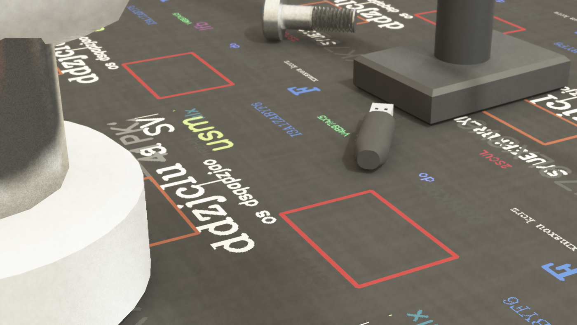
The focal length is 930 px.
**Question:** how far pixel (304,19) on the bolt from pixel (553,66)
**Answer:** About 0.121m.

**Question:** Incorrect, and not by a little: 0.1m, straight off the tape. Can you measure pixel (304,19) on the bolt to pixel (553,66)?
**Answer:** 0.1m.

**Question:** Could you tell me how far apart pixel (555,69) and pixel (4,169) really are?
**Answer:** About 0.2m.

